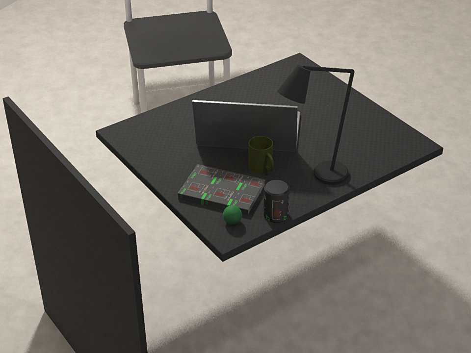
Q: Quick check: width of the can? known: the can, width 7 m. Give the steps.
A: 7 m can't be right, so I'll go by the picture.
Distance from the camera ≈ 264.5 cm
Edge pixels: (264, 200), (288, 201)
Span in pixels = √((288 - 264)² + (201 - 200)²) = 24 px
Focal length ≈ 900 px
Real span = distance from the camera × span in pixels / focal length = 264.5 × 24 / 900 = 7.1 cm
